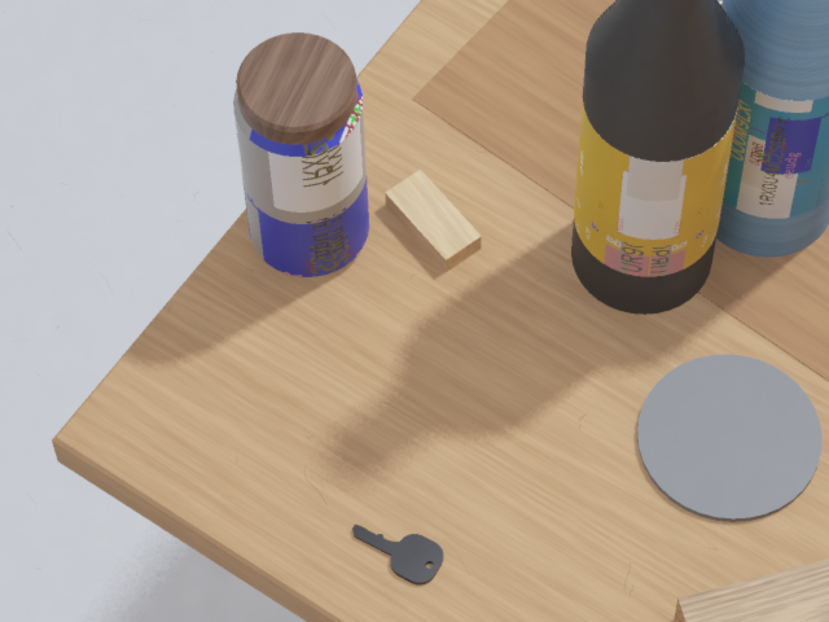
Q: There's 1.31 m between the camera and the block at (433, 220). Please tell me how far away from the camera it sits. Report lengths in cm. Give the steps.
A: Depth ≈ 131.0 cm, as given
Answer: 131.0 cm
